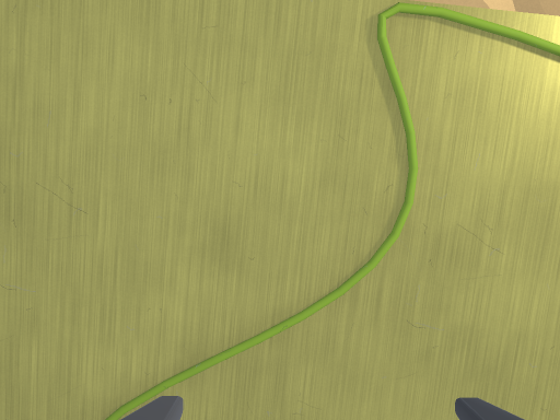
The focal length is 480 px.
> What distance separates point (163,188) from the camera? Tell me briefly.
Around 9.1 inches.
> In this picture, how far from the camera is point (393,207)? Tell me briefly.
Maybe 9.2 inches.
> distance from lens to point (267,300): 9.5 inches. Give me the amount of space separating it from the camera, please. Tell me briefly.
From what you told me, 9.5 inches.
